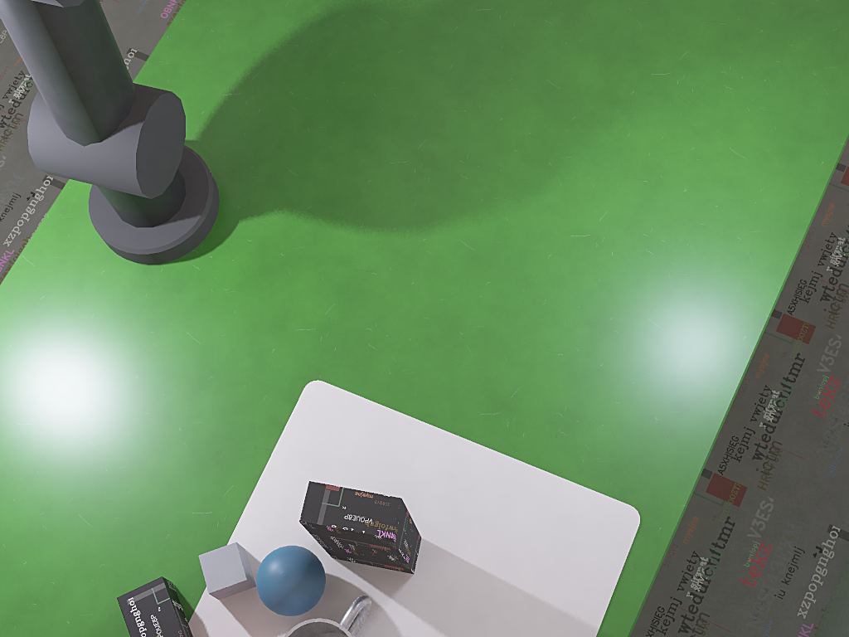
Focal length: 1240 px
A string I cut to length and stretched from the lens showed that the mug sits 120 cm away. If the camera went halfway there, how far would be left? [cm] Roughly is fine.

60 cm

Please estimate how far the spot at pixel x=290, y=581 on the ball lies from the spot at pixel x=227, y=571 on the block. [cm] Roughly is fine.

8 cm

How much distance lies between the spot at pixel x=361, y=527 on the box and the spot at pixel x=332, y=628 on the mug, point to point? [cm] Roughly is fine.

16 cm

